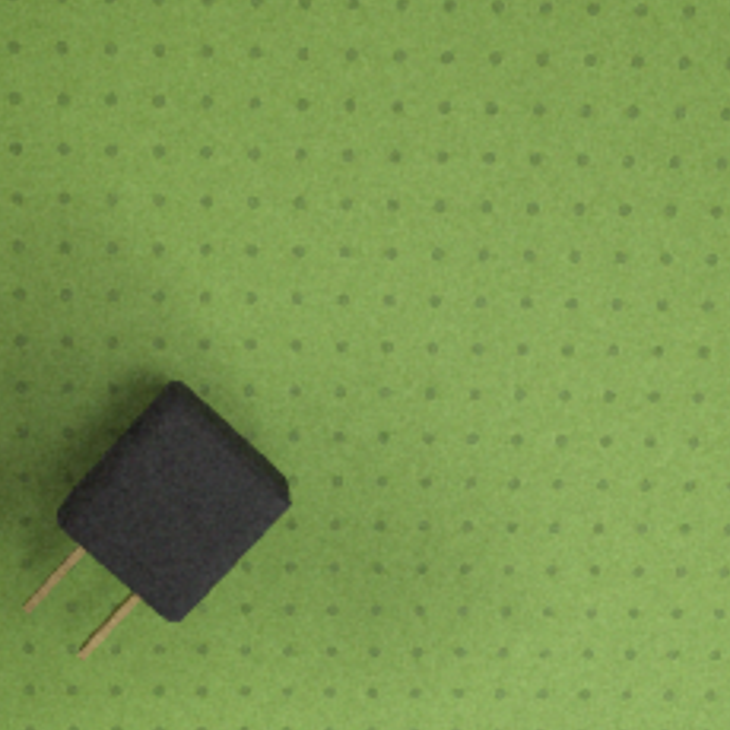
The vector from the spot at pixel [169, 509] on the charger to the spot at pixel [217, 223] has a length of 53 mm.
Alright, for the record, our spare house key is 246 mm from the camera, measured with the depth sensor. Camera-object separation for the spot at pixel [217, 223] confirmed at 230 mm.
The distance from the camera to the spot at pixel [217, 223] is 230 mm.
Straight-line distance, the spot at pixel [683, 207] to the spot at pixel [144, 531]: 112 mm.
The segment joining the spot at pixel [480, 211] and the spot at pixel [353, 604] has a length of 75 mm.
